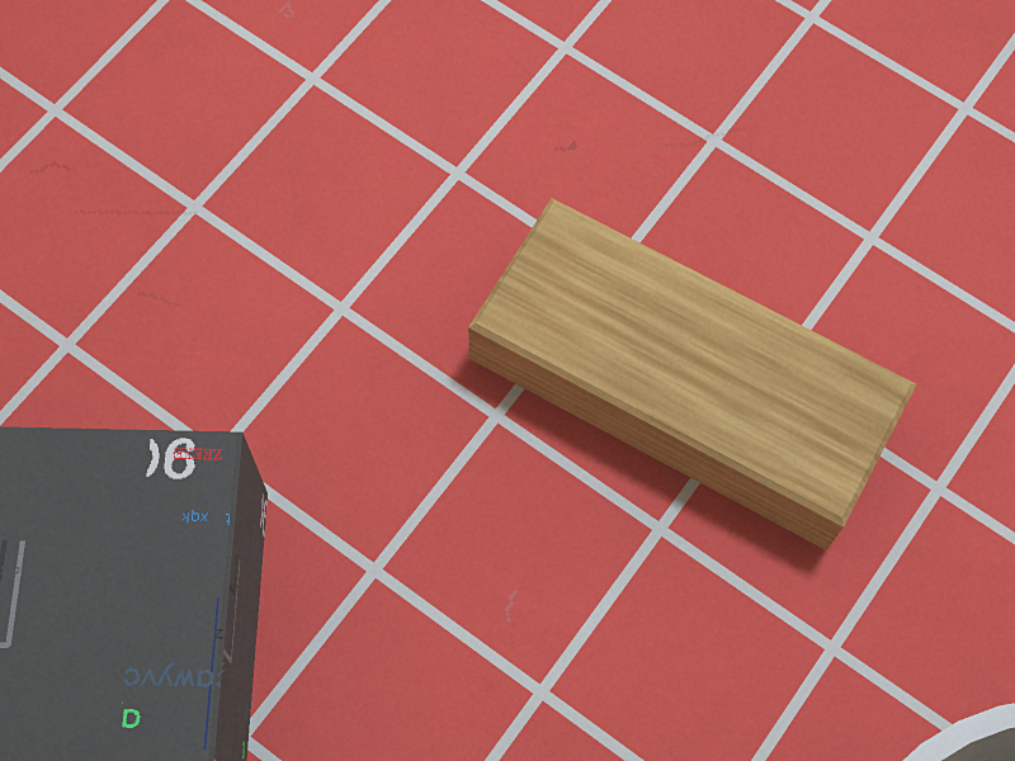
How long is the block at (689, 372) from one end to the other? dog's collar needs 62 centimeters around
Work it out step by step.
Depth ≈ 31.1 cm
Endpoints: (501, 275), (873, 468)
Apparent size = √((873 - 501)² + (468 - 275)²) = 419 px
Focal length ≈ 1580 px
Physical size = depth · apparent size / focal length = 31.1 · 419 / 1580 = 8.2 cm
